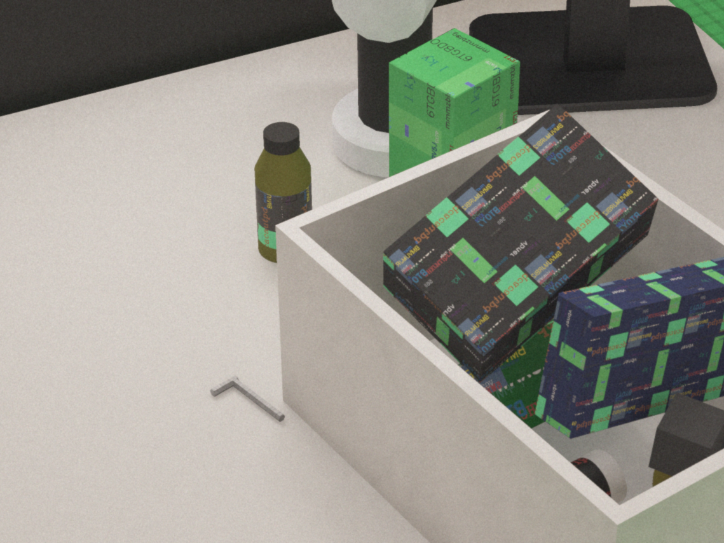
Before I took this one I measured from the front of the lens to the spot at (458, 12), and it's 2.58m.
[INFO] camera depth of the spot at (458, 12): 2.58m.
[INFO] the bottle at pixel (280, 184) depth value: 2.13m.
